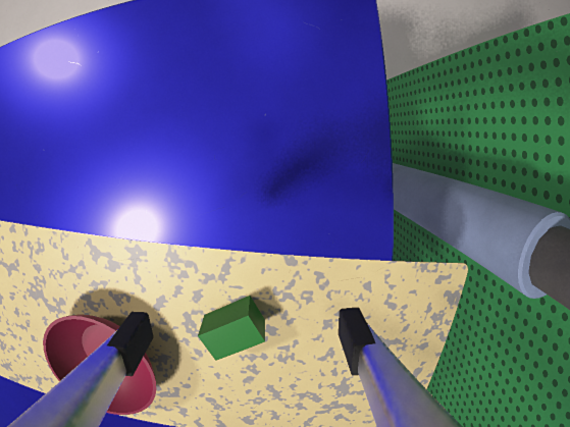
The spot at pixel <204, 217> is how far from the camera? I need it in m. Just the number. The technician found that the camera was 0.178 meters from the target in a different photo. 0.241
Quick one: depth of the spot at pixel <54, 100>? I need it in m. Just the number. 0.211
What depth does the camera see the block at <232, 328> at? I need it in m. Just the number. 0.228
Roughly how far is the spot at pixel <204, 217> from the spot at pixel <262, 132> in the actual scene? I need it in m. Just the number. 0.075
